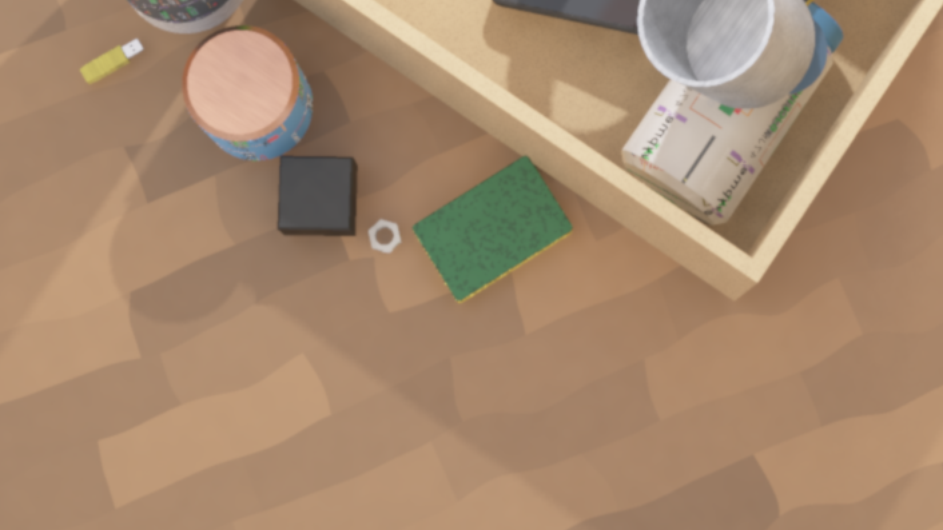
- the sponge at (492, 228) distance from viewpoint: 1.62 m
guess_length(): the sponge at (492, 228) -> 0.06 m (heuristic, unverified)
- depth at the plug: 1.66 m
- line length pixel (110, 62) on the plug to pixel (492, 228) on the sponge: 0.28 m
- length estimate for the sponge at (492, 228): 0.09 m
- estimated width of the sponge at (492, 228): 0.06 m
